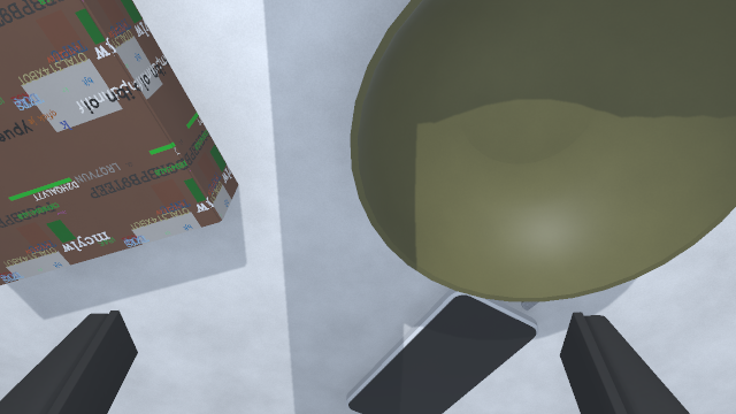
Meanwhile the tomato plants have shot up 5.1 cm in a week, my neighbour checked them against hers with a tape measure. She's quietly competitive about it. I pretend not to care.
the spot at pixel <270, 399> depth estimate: 37.7 cm
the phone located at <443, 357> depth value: 33.2 cm
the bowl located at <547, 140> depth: 24.5 cm
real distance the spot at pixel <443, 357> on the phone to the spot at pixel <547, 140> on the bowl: 16.6 cm
